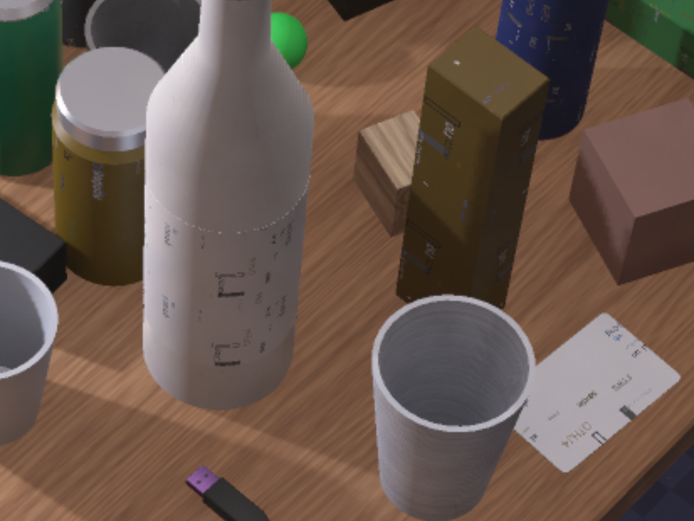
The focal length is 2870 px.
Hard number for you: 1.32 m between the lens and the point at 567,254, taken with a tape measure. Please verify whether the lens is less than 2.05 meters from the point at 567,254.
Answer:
Yes.
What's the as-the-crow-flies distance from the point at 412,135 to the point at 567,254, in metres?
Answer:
About 0.09 meters.
